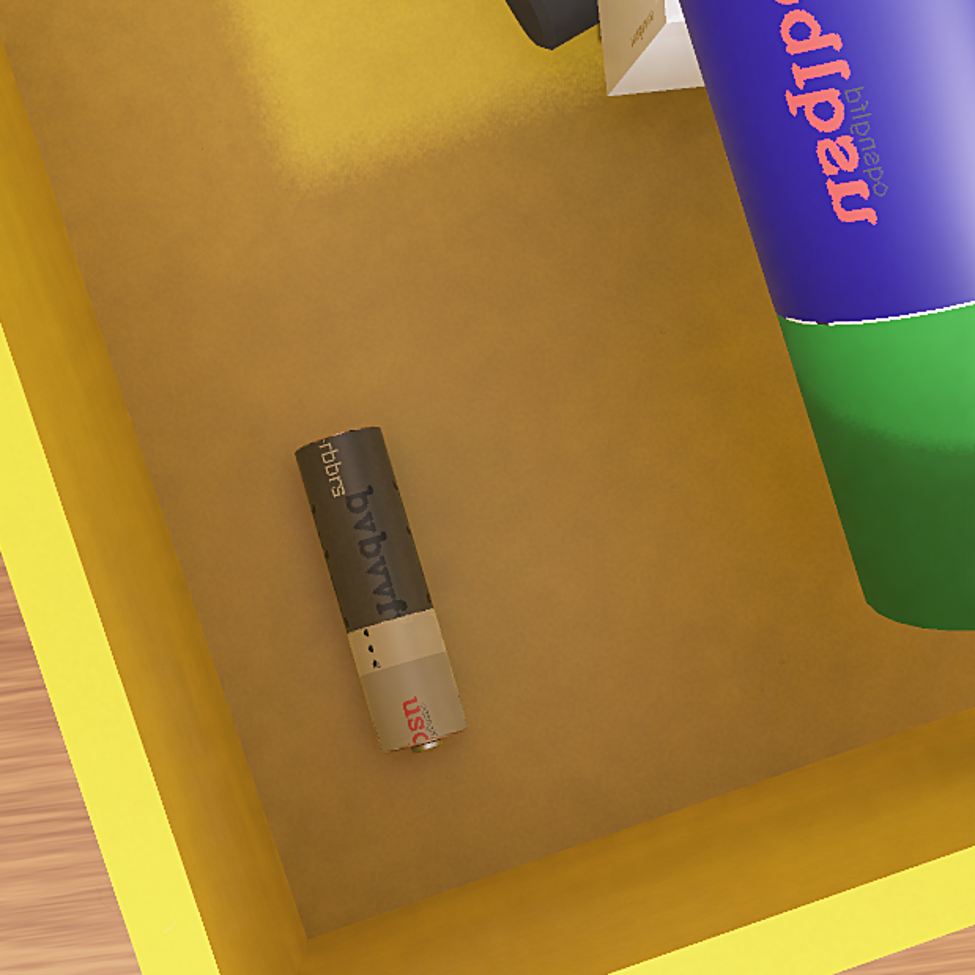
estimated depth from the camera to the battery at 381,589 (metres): 0.39
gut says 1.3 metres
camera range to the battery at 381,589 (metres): 0.39
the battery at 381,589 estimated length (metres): 0.05
